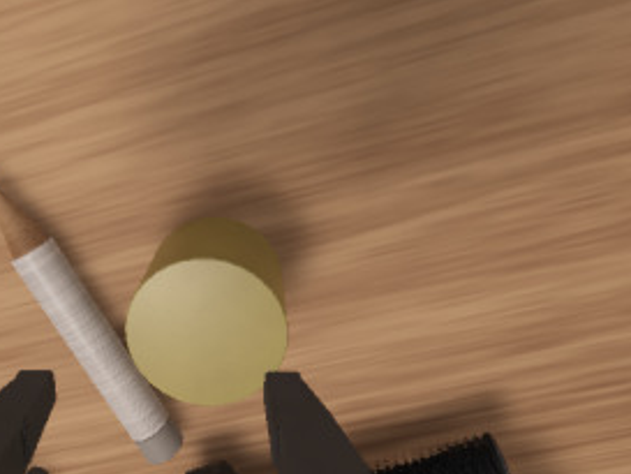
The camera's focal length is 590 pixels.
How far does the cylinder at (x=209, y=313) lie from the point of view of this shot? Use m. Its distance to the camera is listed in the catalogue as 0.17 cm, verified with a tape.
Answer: It looks closer to 0.172 m, so I'd double-check that 0.17 cm.
